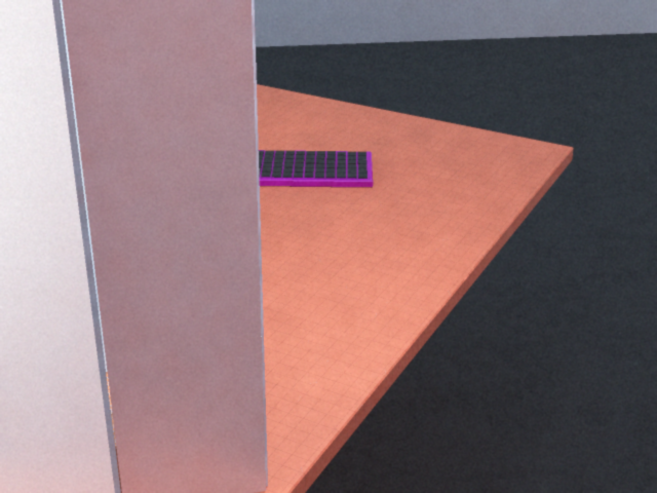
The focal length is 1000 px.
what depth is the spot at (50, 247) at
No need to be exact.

about 90 centimetres

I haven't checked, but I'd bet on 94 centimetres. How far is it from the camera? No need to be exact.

about 90 centimetres

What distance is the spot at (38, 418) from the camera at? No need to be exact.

about 100 centimetres

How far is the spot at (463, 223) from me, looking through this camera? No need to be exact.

about 165 centimetres

